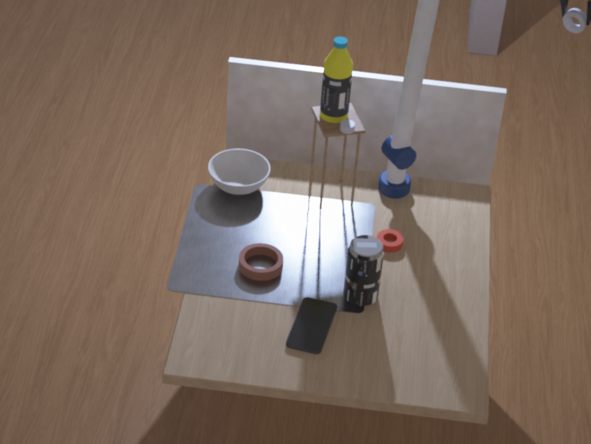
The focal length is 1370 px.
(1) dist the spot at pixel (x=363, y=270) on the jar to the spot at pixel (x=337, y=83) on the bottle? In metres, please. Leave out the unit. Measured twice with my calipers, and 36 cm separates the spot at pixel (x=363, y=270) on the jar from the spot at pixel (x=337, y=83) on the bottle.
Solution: 0.36
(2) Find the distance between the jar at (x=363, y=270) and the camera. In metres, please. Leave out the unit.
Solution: 2.4
